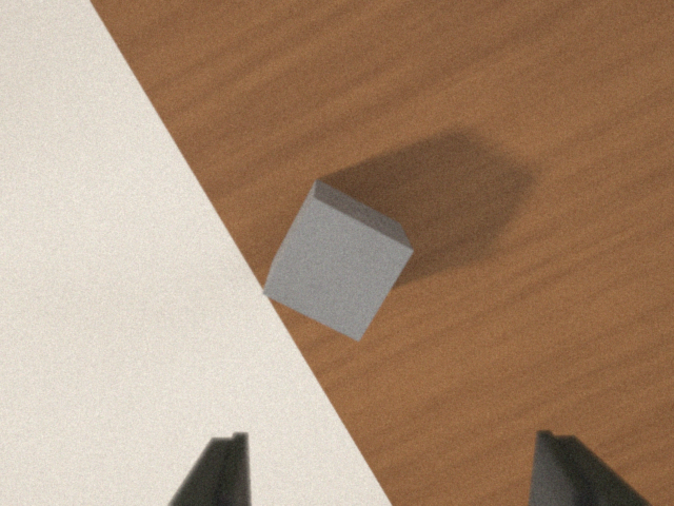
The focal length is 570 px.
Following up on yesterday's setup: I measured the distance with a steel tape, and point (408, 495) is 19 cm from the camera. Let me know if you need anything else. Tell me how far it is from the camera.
19 cm.
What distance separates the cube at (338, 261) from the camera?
13.7 cm.
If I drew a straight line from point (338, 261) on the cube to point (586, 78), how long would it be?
8.4 cm.
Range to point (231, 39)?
14.8 cm.
